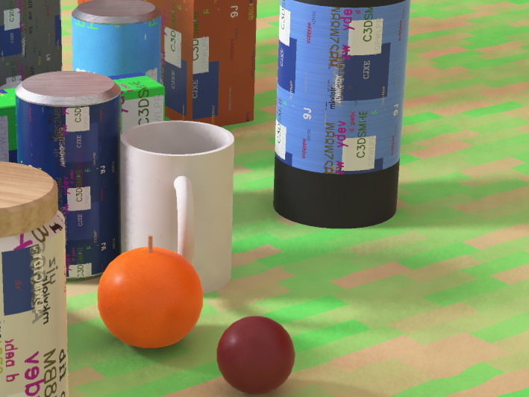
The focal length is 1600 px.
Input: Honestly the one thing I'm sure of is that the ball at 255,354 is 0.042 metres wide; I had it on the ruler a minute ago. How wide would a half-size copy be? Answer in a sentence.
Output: It works out to 0.021 metres.
